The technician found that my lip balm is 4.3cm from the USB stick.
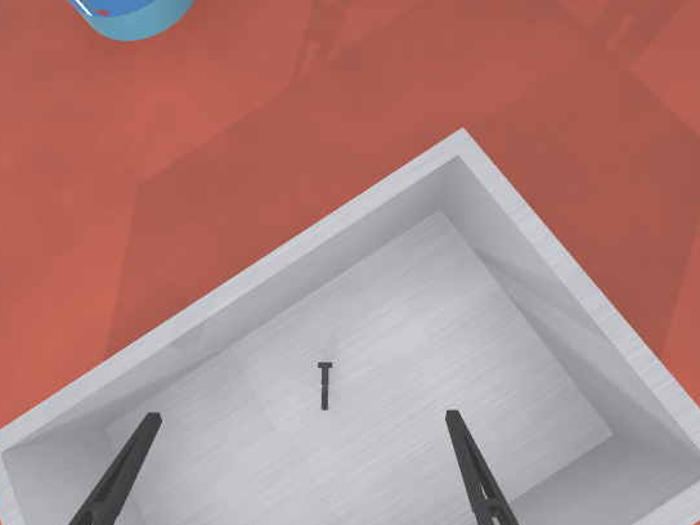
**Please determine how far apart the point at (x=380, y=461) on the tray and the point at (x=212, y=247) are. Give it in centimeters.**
11.5

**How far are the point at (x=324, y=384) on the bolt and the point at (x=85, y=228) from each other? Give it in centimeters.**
13.9

